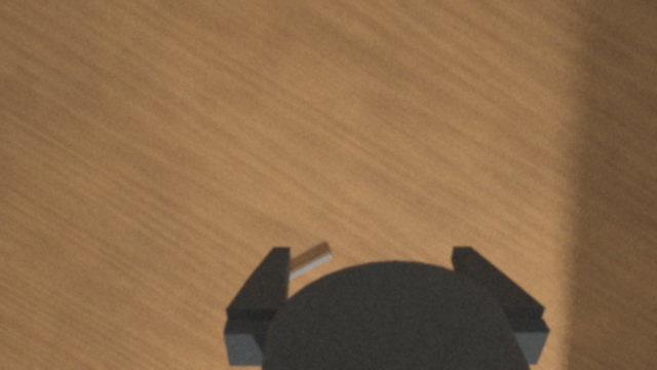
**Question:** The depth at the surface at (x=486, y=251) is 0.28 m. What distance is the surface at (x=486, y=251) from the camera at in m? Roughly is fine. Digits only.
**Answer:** 0.28

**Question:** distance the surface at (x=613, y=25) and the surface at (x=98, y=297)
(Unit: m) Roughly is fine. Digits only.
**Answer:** 0.41

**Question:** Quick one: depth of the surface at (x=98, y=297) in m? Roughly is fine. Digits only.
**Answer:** 0.34

